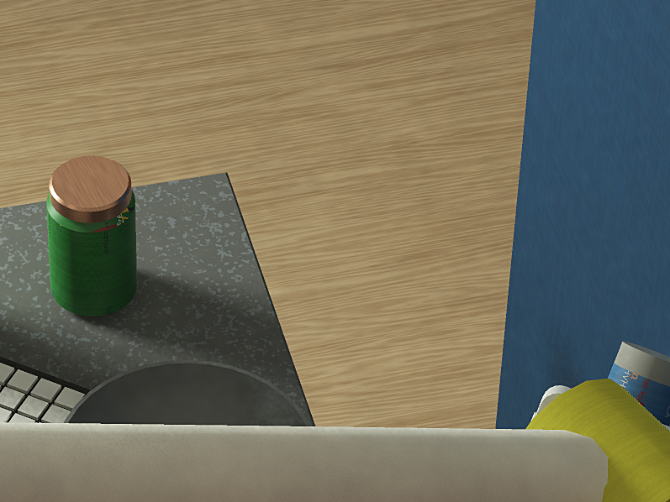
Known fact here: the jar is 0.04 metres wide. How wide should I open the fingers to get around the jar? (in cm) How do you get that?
True span ≈ 4.0 cm (as stated)
So the width is 4.0 cm.
